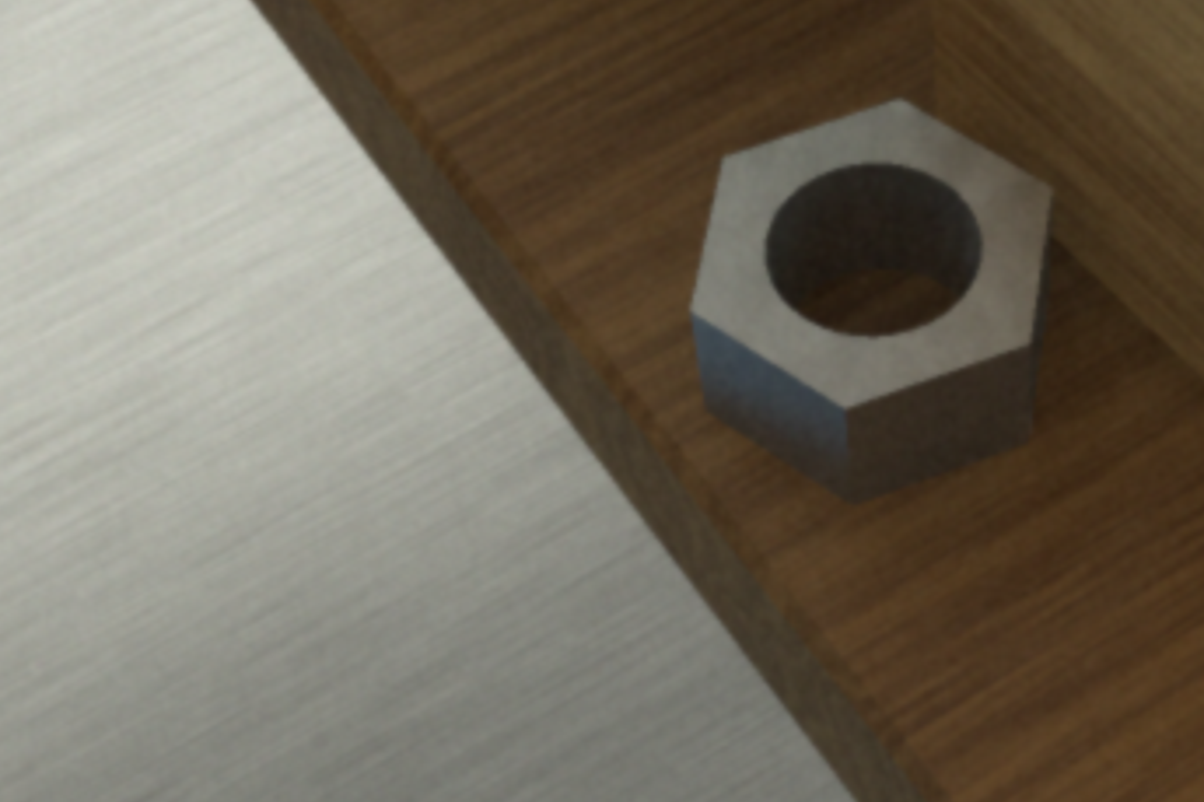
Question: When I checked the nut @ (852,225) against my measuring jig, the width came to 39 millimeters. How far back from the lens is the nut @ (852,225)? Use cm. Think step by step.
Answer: Actual size ~ 3.9 cm (your figure)
Endpoints: (699, 277), (1042, 326)
Size in pixels = sqrt((1042 - 699)**2 + (326 - 277)**2) = 346 px
Focal length ~ 2960 px
Depth = focal length * actual size / size in pixels = 2960 * 3.9 / 346 = 33.4 cm
